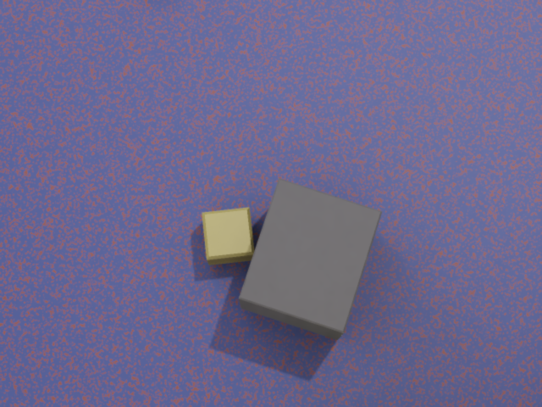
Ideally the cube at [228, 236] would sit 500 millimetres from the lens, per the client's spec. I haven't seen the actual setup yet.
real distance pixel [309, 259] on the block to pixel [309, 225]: 16 millimetres
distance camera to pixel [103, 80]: 605 millimetres
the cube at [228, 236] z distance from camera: 566 millimetres
